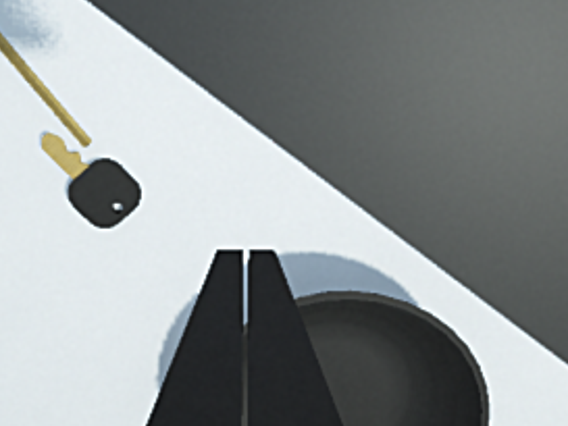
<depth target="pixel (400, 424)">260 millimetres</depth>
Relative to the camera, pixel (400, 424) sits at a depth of 260 millimetres.
